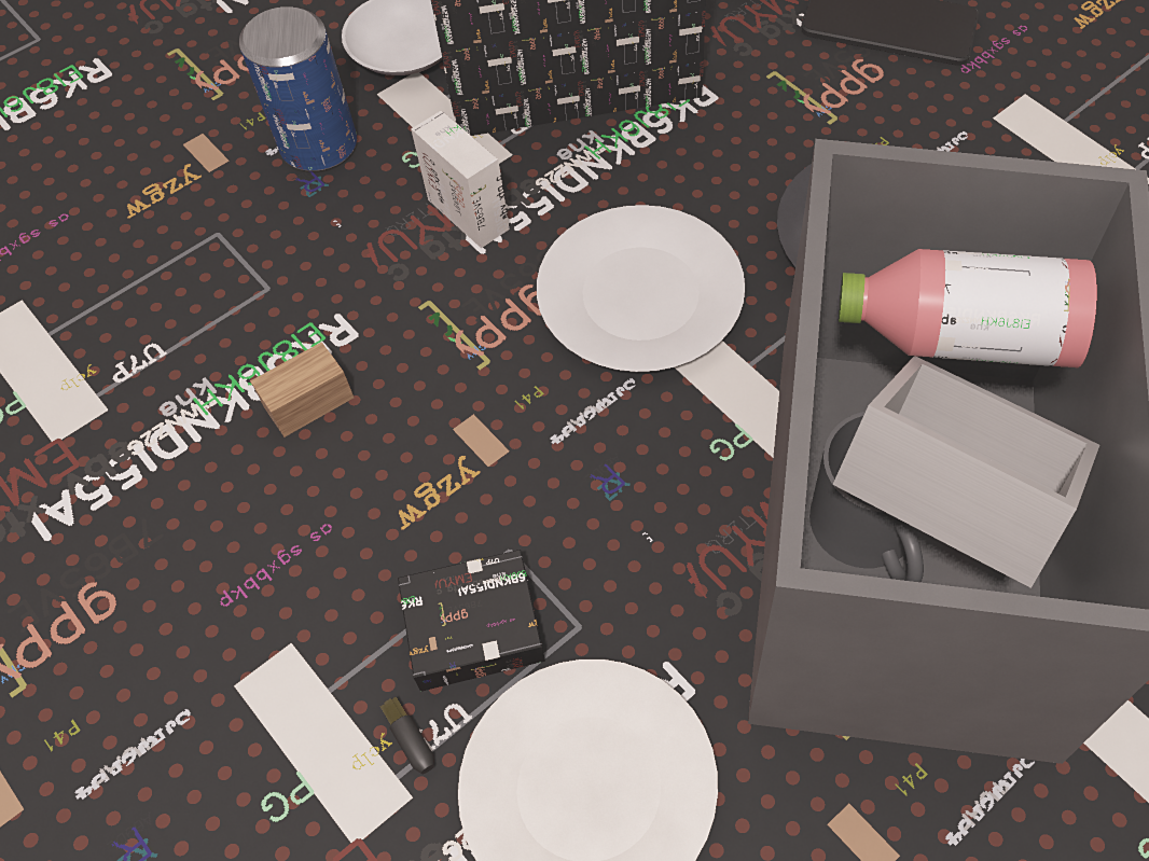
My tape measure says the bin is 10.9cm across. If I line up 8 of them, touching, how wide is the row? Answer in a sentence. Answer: It works out to 87.2cm.
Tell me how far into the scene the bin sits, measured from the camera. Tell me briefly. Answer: Depth: 59.3cm.
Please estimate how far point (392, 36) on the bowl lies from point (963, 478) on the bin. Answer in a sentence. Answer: I get 66.6cm.
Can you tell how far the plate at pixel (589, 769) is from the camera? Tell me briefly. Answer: Depth: 70cm.
